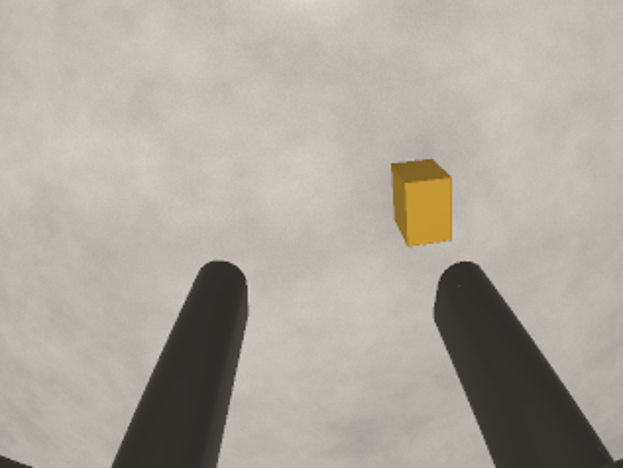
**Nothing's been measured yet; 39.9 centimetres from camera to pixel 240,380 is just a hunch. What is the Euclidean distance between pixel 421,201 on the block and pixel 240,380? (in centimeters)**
14.7 centimetres

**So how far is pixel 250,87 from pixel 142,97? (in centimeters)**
4.9 centimetres

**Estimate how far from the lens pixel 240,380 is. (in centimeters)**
23.5 centimetres

